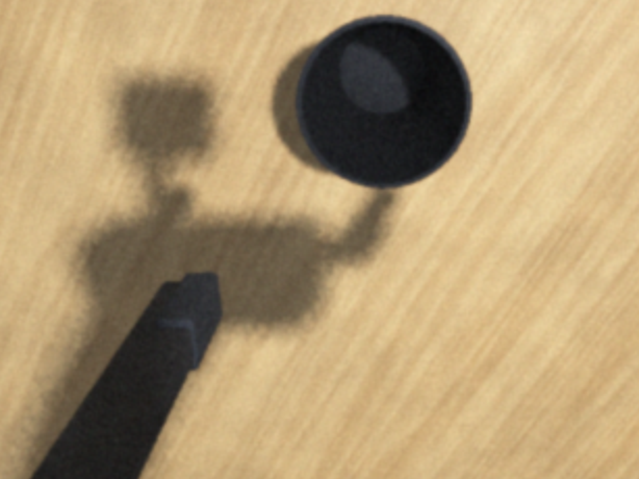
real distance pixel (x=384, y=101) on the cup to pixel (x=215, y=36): 11.5 cm.
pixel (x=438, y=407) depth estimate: 49.6 cm.
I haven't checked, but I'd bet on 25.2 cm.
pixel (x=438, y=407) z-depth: 49.6 cm.
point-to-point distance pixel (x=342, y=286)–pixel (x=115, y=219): 16.8 cm.
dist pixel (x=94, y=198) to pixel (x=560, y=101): 32.6 cm.
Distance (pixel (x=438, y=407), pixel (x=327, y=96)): 27.4 cm.
